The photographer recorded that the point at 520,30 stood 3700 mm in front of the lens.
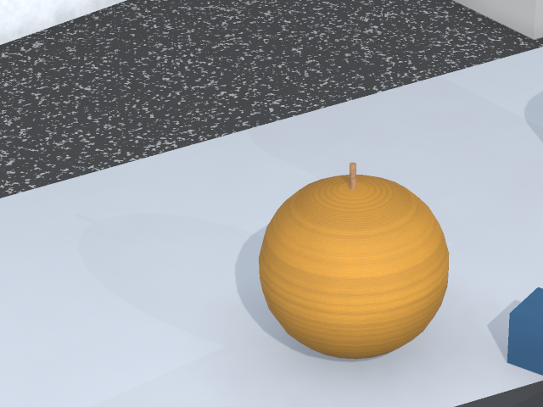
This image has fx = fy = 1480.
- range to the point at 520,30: 3700 mm.
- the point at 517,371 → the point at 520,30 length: 3144 mm.
